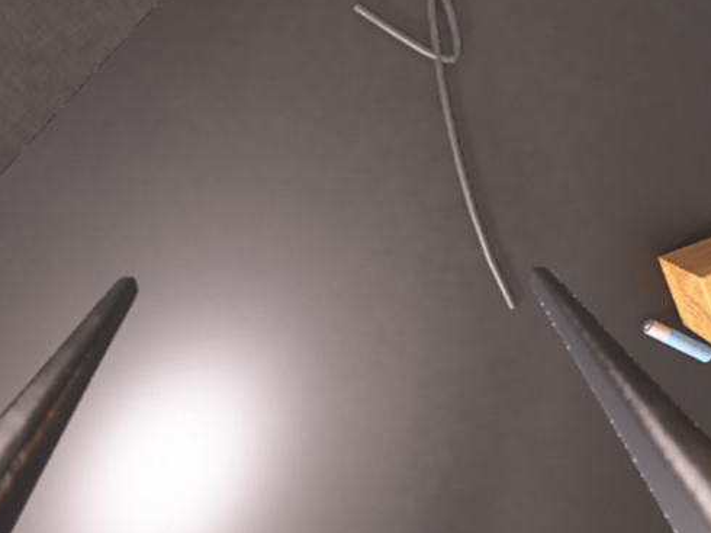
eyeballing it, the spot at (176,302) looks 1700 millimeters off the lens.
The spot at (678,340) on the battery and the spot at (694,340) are 12 millimeters apart.
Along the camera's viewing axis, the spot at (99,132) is 373 millimeters out.
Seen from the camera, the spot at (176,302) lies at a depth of 402 millimeters.
